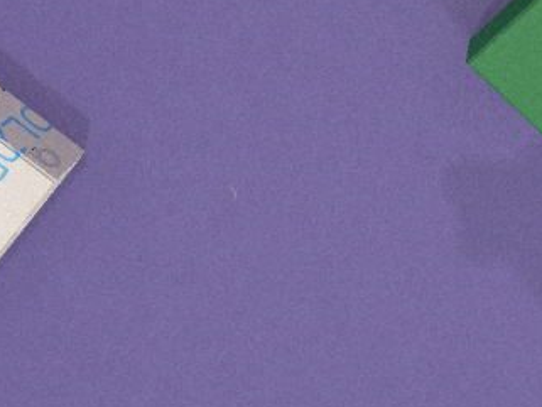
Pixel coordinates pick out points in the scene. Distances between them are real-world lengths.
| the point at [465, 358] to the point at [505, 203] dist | 7.6 cm |
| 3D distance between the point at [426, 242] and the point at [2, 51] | 16.9 cm |
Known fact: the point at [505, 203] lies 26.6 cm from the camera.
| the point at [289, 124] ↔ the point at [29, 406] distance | 20.9 cm |
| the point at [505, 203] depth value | 26.6 cm |
